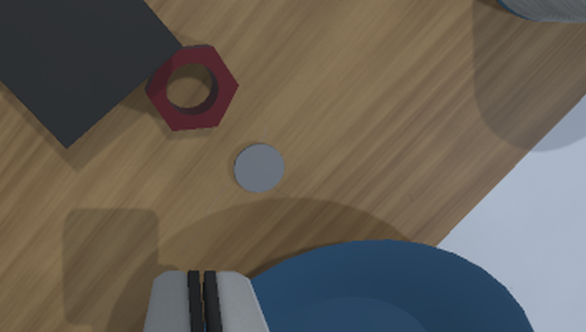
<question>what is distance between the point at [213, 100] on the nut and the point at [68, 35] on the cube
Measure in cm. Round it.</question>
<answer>7cm.</answer>
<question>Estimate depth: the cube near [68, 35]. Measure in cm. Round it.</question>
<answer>14cm.</answer>
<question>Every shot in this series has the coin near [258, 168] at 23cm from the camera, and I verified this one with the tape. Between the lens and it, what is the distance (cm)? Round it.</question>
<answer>23cm.</answer>
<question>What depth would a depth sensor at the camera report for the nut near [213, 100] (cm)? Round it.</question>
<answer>20cm.</answer>
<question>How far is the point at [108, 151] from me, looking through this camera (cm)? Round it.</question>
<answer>21cm.</answer>
